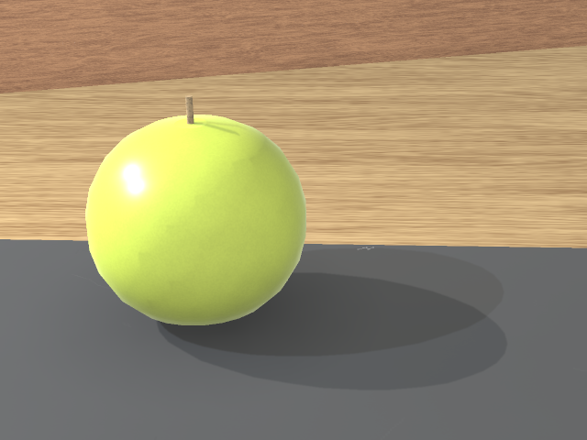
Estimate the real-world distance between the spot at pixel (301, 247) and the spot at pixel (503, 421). about 10 centimetres
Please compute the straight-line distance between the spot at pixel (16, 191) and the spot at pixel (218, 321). about 244.9 centimetres
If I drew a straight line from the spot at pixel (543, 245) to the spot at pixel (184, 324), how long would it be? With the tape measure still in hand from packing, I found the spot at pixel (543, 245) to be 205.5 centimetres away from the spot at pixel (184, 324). 205.5 centimetres
